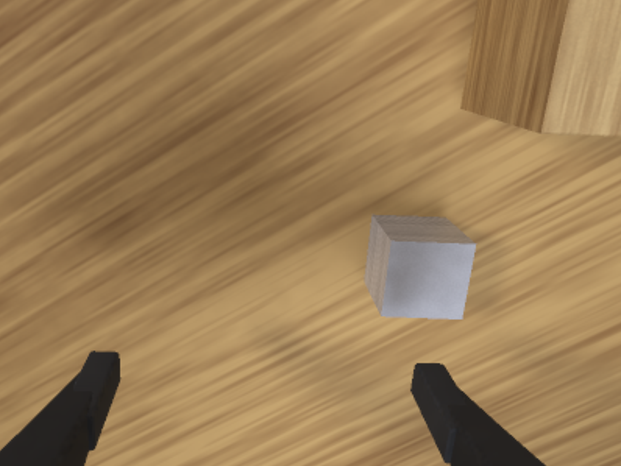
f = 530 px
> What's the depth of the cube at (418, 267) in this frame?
19.3cm
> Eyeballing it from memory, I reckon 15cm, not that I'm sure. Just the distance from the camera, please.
19.3cm
